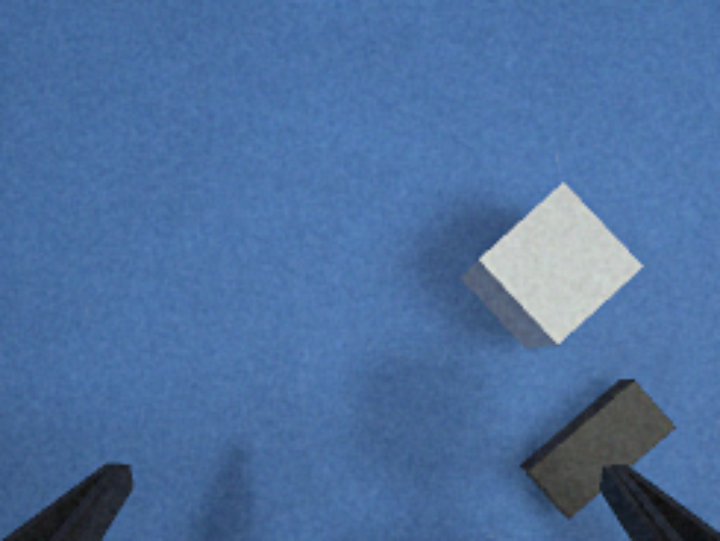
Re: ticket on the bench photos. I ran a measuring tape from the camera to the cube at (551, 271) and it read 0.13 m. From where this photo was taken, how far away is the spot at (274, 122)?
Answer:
0.164 m
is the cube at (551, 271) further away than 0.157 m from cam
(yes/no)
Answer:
No
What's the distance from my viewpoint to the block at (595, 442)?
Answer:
0.14 m
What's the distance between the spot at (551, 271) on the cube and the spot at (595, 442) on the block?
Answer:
0.046 m
